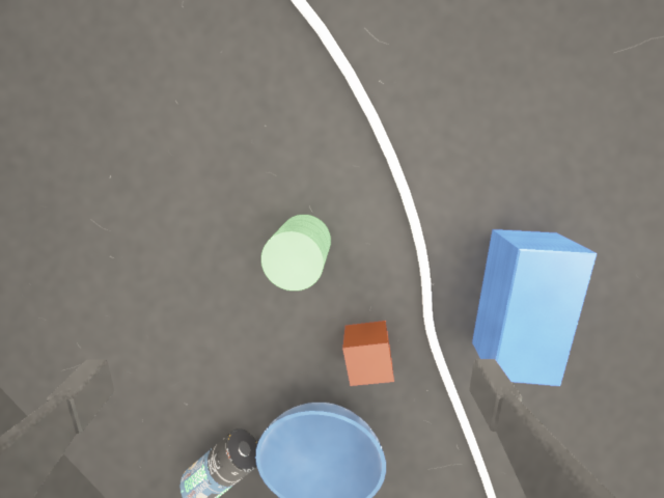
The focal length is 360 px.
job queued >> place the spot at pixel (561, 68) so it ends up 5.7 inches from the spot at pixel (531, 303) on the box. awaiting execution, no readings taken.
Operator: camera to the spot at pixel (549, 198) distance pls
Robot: Approximately 8.7 inches.
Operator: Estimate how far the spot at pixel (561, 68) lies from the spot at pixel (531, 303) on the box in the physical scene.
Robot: Approximately 5.2 inches.
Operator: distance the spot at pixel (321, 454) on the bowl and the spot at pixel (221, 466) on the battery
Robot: Approximately 3.1 inches.
